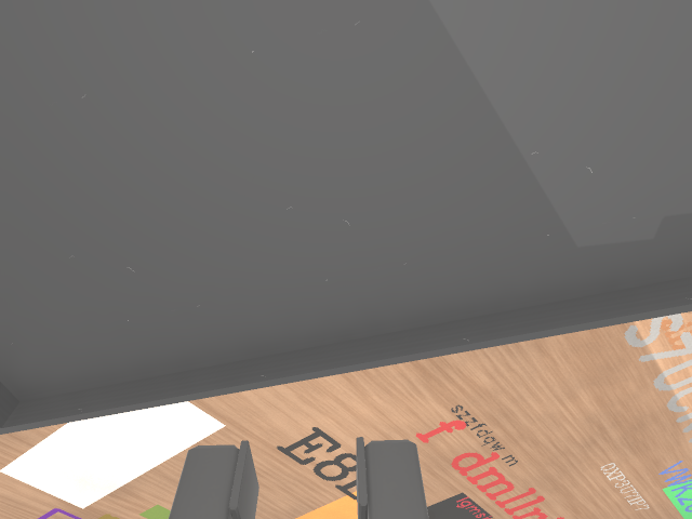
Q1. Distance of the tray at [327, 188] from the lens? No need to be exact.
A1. 13 centimeters or so.

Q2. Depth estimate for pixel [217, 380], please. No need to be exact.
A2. Around 17 centimeters.

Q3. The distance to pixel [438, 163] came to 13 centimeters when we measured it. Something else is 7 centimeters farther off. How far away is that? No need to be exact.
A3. Going by the figure you gave, it's 20 centimeters.

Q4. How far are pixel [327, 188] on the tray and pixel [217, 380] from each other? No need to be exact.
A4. I get 8 centimeters.

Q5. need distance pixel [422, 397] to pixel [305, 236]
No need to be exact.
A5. 9 centimeters

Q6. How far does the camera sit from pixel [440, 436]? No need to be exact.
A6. The camera is 21 centimeters from pixel [440, 436].

